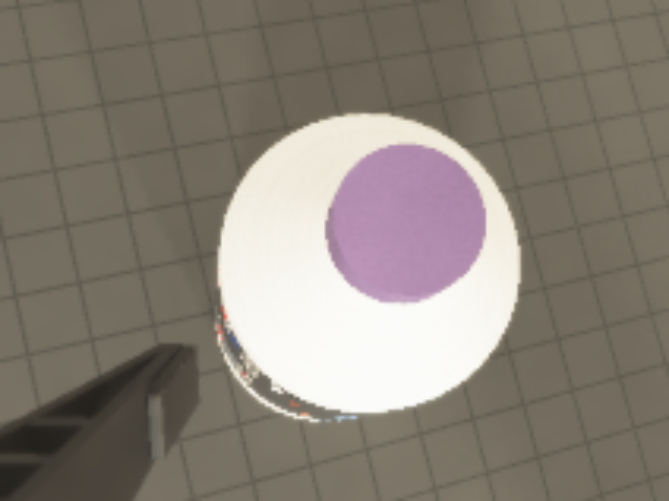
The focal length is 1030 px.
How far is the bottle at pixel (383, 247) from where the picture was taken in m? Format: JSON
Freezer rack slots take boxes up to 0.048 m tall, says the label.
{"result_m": 0.197}

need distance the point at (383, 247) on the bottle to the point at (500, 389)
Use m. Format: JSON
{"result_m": 0.159}

